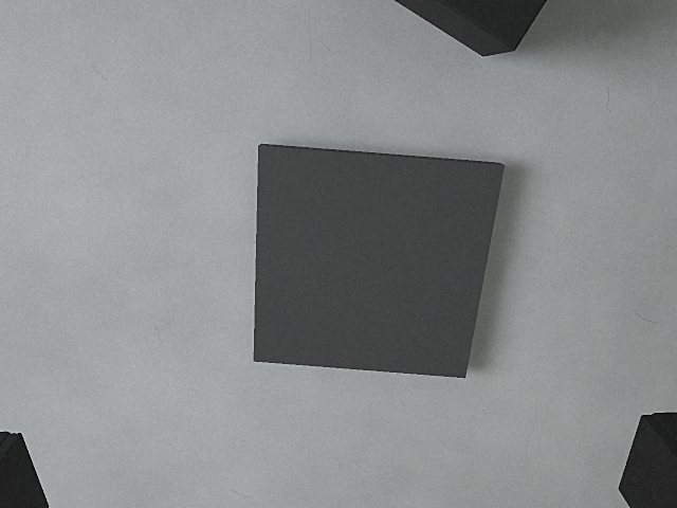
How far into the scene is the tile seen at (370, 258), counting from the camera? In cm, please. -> 17.3
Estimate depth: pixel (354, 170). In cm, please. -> 16.3
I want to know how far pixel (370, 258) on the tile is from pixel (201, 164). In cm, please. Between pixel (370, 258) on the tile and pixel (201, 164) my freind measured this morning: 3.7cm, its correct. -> 3.7
